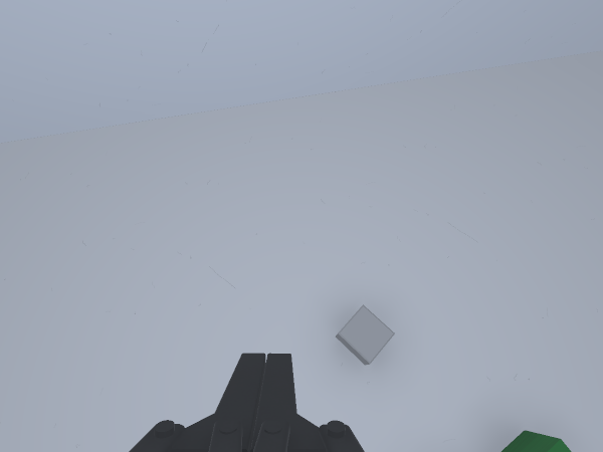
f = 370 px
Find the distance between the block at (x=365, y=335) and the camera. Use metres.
0.26
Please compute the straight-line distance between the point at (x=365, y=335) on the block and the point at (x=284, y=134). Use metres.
0.21
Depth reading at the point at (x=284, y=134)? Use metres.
0.36
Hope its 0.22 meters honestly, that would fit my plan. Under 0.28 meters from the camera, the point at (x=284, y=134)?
Nope.
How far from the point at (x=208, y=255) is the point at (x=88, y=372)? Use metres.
0.12
